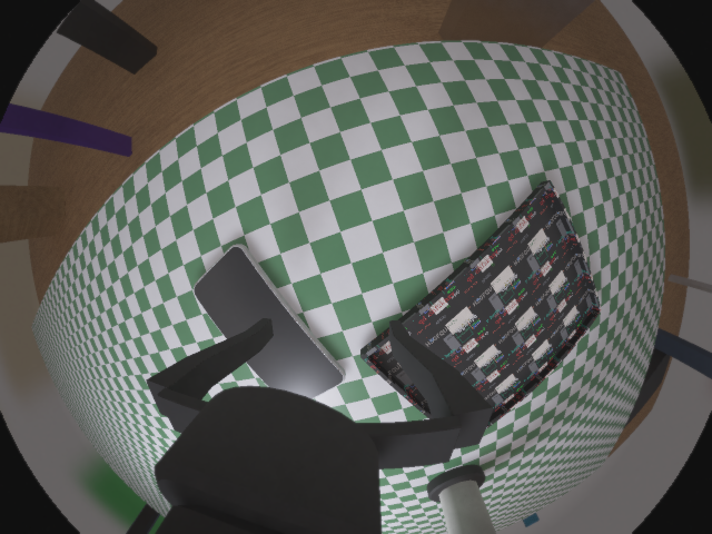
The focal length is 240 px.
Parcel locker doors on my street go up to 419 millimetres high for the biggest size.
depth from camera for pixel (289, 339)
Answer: 191 millimetres
